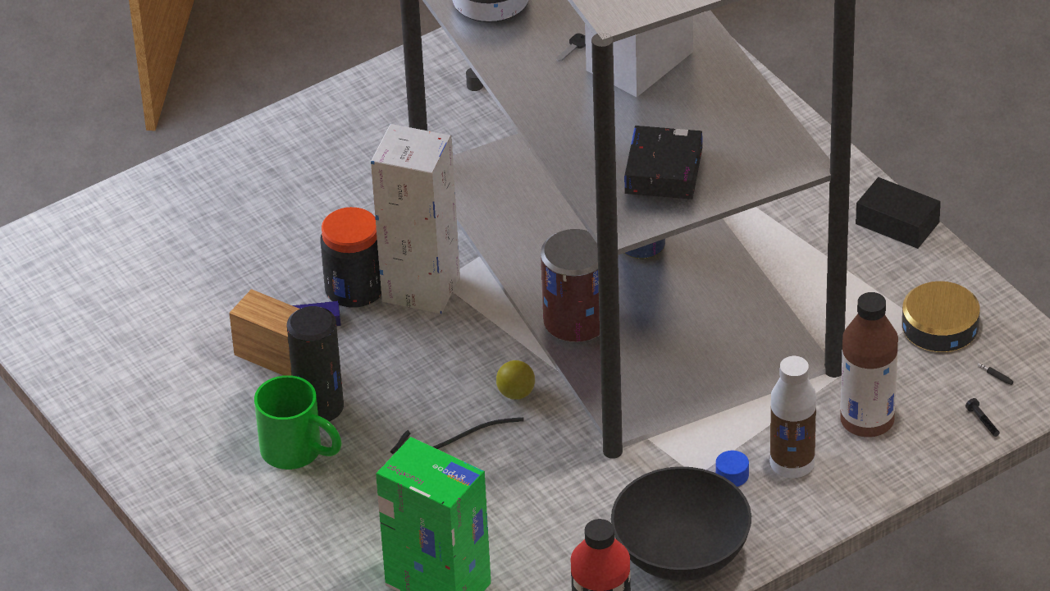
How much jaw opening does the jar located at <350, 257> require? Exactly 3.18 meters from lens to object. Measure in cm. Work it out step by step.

Depth ≈ 318.0 cm, as given
Edge pixels: (322, 259), (377, 255)
Apparent span = √((377 - 322)² + (259 - 255)²) = 55 px
Focal length ≈ 3950 px
Real span = depth · apparent span / focal length = 318.0 · 55 / 3950 = 4.4 cm
